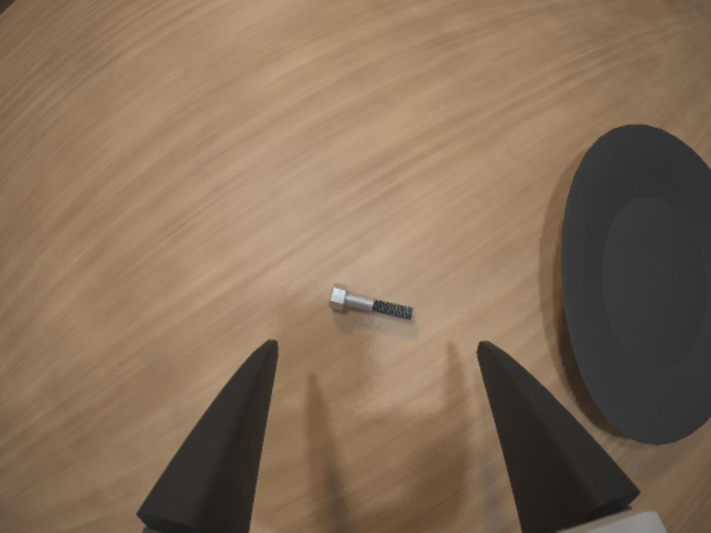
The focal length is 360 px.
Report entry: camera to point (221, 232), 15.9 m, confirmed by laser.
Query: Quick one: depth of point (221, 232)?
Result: That 15.9 m doesn't fit this picture. I'd estimate 15.9 centimeters.
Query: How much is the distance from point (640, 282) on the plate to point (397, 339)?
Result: 13.8 centimeters
